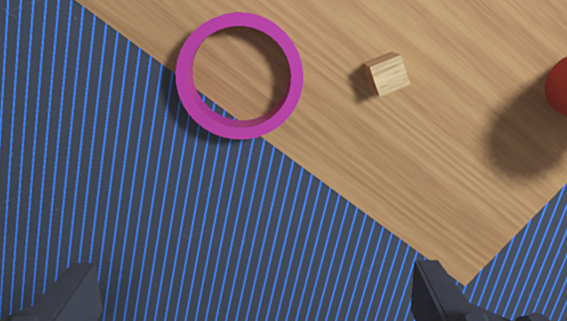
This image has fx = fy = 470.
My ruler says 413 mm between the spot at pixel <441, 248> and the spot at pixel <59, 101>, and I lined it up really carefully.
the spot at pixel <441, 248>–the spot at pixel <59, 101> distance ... 413 mm
